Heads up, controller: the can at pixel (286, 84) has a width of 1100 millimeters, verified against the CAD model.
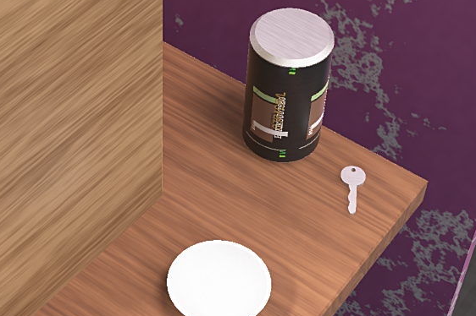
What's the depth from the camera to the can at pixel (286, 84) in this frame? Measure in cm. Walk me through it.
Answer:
1100 millimeters can't be right, so I'll go by the picture.
Actual size ≈ 6.4 cm
Edge pixels: (245, 82), (326, 88)
Size in pixels = √((326 - 245)² + (88 - 82)²) = 81 px
Focal length ≈ 1180 px
Distance = focal length × actual size / size in pixels = 1180 × 6.4 / 81 = 93.2 cm
